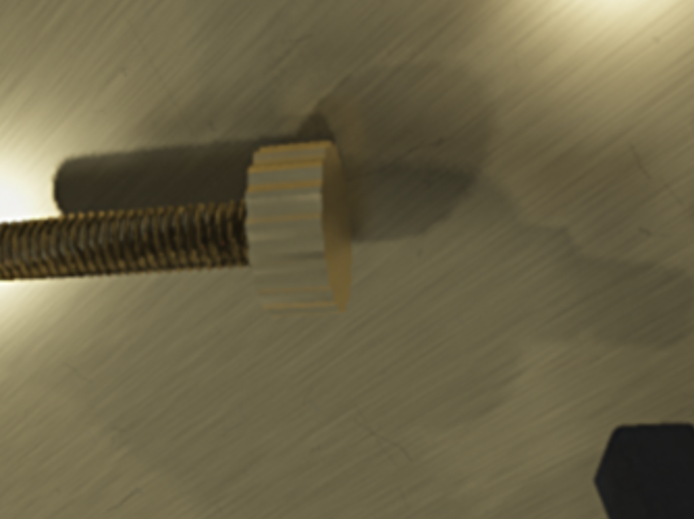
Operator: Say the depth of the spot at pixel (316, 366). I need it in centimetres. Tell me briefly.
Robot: 16.5 cm.
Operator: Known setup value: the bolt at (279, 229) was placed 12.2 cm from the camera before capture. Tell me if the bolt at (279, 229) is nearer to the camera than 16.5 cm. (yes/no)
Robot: yes
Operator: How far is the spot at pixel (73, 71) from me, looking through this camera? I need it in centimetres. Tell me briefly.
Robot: 14.3 cm from the camera.
